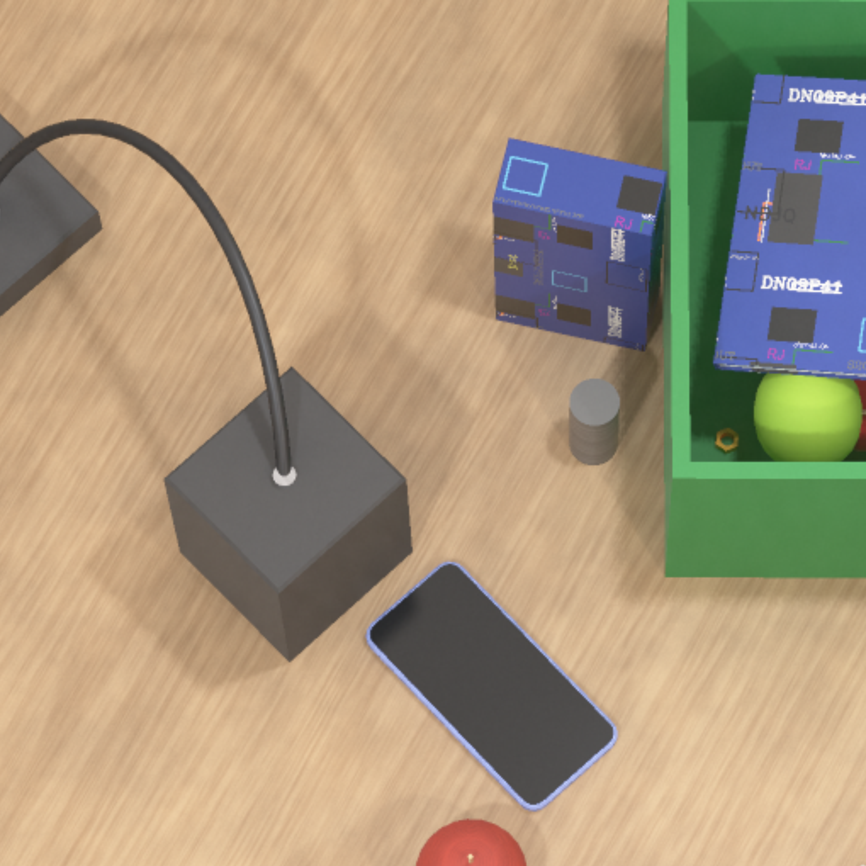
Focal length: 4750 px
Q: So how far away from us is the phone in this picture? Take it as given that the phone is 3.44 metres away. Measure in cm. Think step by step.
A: Distance from the camera = 344.0 cm (given)
No estimate is needed, so the answer is 344.0 cm.
